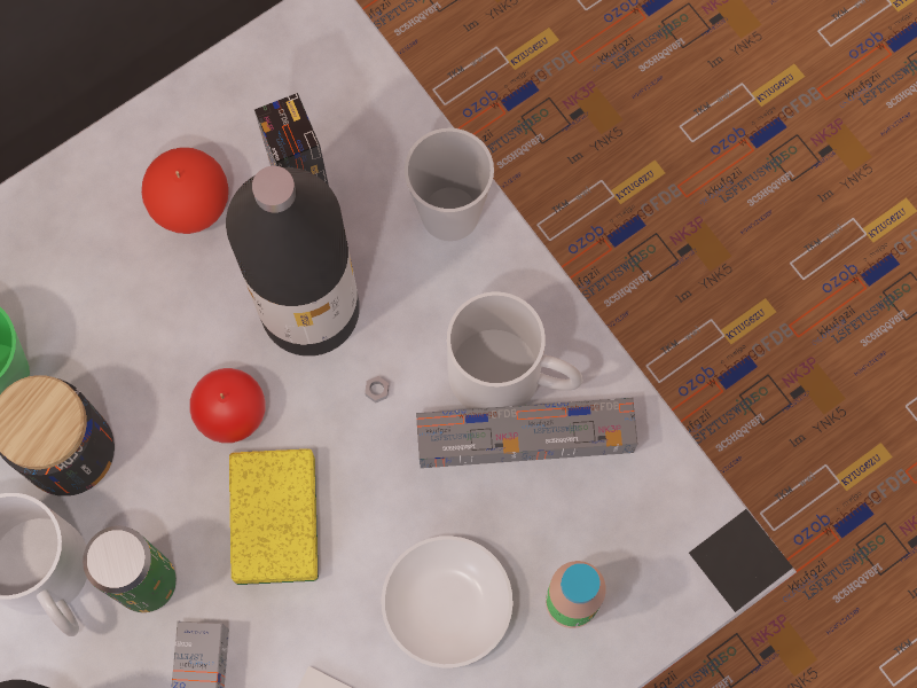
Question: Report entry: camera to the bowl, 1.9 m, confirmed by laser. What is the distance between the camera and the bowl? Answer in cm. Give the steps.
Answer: Depth = 190.0 cm (given)
No estimate is needed, so the answer is 190.0 cm.
